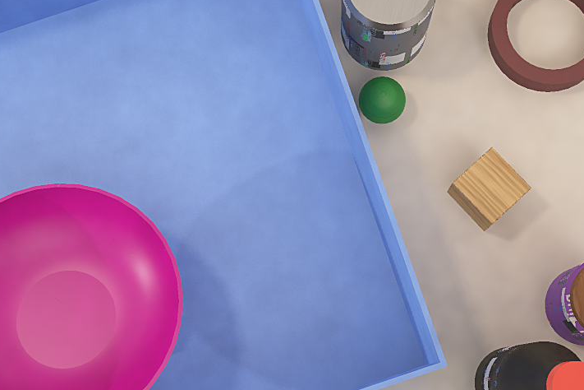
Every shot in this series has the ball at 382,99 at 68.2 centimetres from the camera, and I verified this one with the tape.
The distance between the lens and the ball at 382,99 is 68.2 centimetres.
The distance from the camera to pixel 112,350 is 63.9 centimetres.
